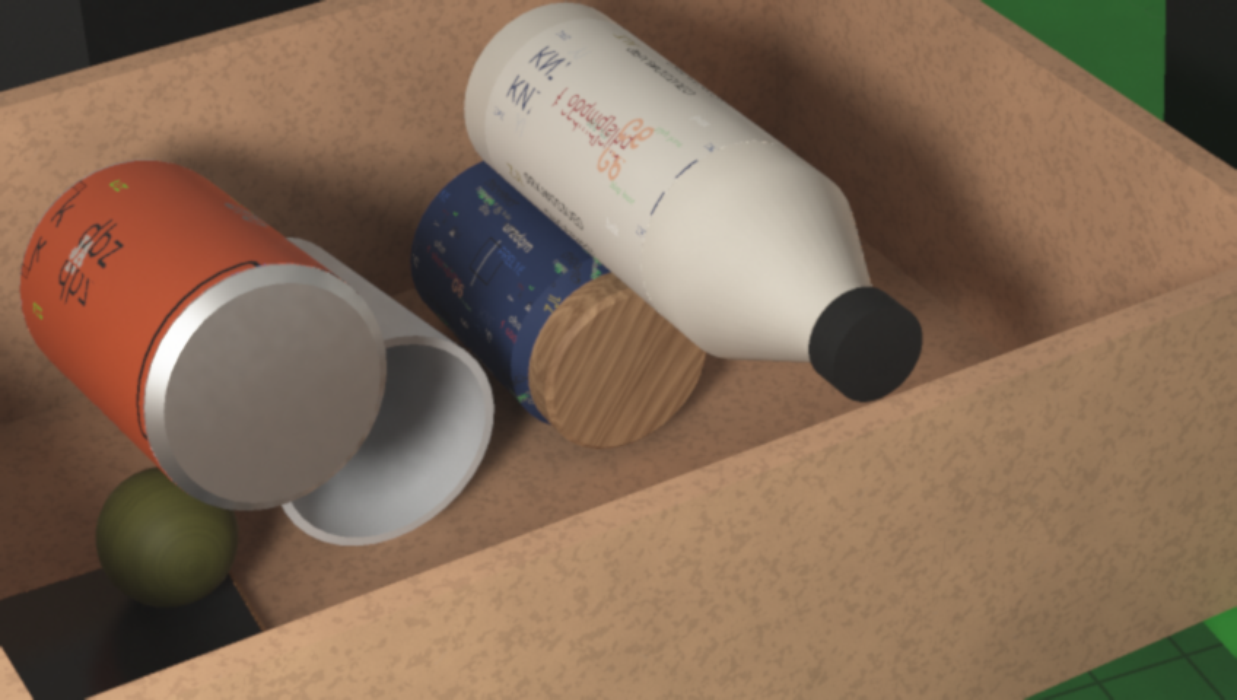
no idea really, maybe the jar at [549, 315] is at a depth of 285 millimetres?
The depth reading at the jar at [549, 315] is 900 millimetres.
